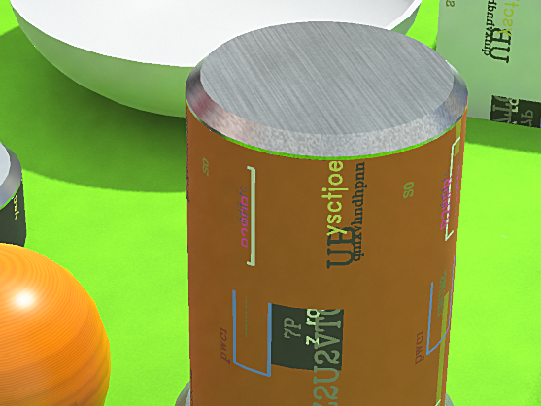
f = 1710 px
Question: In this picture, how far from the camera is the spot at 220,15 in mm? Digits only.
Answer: 813

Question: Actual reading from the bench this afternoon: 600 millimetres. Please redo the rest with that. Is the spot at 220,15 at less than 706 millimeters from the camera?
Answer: yes

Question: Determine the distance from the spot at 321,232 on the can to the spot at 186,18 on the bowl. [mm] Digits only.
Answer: 293

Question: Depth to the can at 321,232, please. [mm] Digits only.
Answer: 316

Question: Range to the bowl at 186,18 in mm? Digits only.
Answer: 598

